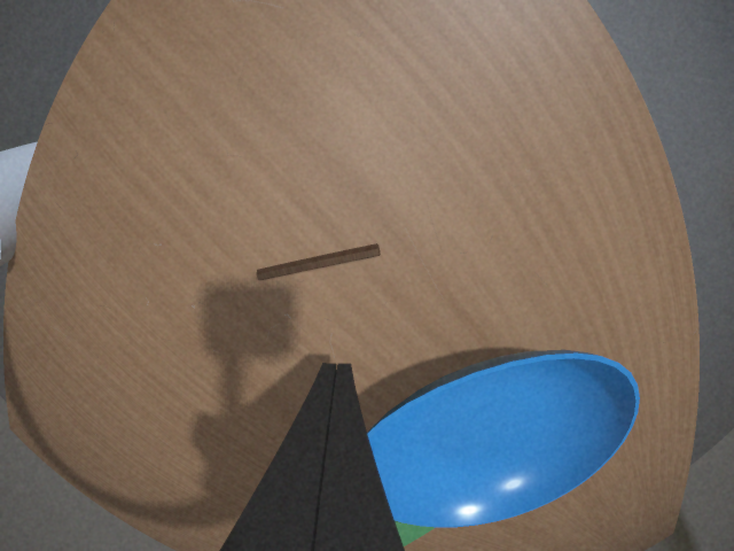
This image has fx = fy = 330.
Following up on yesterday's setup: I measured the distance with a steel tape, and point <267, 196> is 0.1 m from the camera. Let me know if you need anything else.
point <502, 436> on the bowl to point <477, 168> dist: 0.13 m
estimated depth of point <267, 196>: 0.1 m
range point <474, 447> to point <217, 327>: 0.13 m
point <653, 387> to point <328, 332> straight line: 0.19 m
